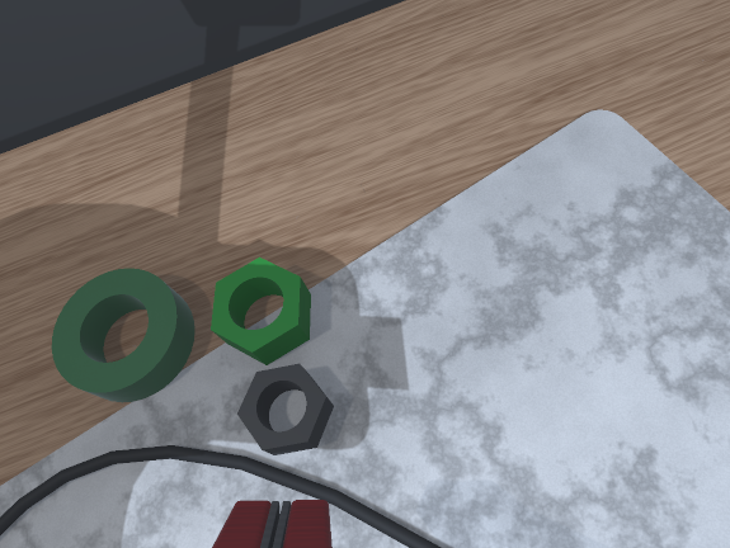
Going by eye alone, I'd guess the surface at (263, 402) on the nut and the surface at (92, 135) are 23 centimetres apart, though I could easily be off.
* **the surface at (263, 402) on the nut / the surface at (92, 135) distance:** 20 centimetres
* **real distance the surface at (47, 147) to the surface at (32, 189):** 2.8 centimetres
